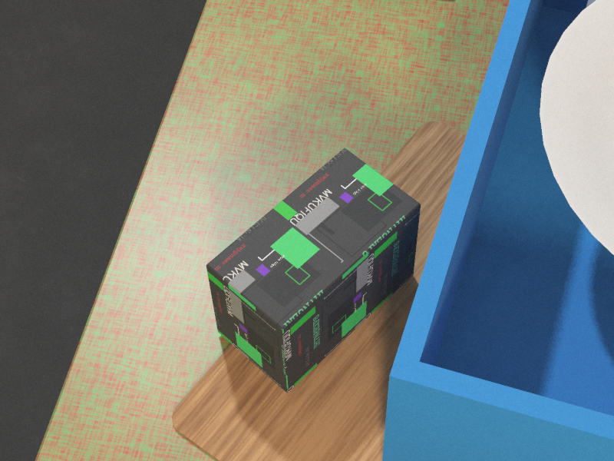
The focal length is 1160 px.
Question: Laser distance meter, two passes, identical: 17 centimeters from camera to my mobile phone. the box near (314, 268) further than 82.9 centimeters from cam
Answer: No.

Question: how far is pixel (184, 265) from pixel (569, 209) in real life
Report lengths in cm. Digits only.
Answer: 25.6

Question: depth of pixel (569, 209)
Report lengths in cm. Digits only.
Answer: 76.3

